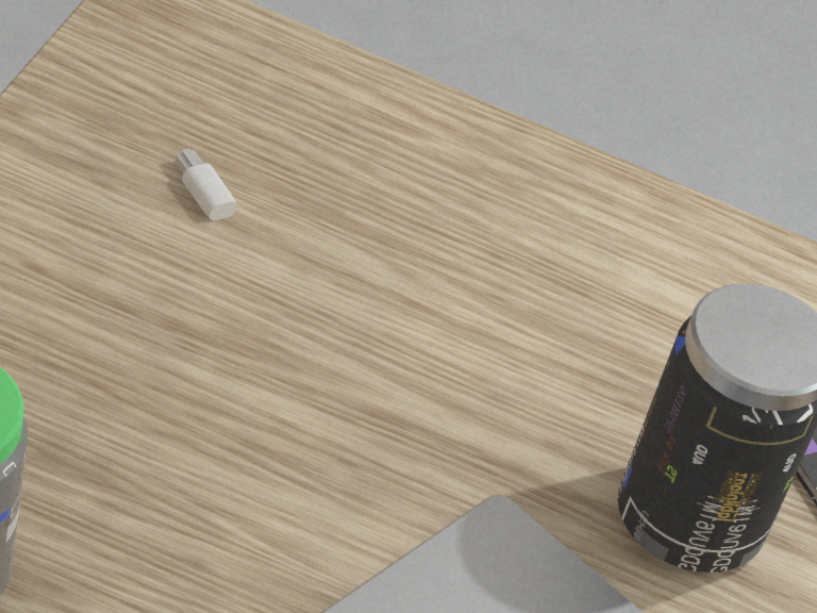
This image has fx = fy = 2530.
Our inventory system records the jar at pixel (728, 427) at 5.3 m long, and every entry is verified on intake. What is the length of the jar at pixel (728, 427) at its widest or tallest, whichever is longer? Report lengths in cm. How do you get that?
5.3 m can't be right, so I'll go by the picture.
Distance ≈ 133.1 cm
Edge pixels: (665, 561), (786, 293)
Size in pixels = √((786 − 665)² + (561 − 293)²) = 294 px
True size = distance × size in pixels / focal length = 133.1 × 294 / 2530 = 15.5 cm
